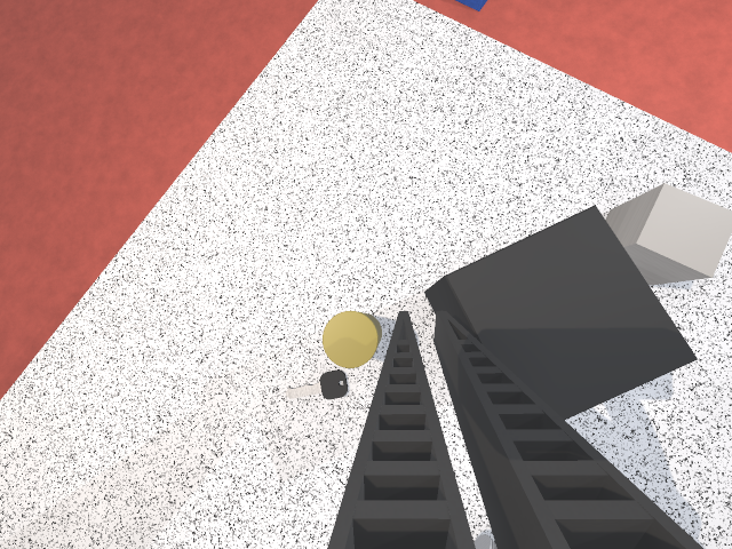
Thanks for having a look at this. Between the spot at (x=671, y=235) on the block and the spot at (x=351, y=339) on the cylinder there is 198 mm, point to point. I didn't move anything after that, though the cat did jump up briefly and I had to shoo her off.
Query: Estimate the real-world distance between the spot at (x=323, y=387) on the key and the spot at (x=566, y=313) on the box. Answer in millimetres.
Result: I get 162 mm.
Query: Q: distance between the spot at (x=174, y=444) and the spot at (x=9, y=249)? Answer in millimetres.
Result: Straight line: 1608 mm.
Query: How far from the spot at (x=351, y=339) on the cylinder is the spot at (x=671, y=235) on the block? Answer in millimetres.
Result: Based on your figure, 198 mm.
